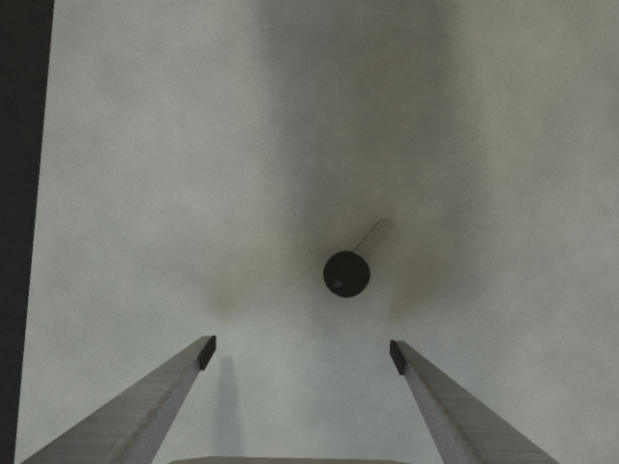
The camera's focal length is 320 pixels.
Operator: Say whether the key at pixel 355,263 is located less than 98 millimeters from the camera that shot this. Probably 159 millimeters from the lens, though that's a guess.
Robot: no
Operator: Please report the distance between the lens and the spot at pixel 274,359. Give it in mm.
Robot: about 152 millimeters
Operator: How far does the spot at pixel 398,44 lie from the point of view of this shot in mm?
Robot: about 134 millimeters
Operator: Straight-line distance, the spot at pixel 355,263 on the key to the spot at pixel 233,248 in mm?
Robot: about 55 millimeters
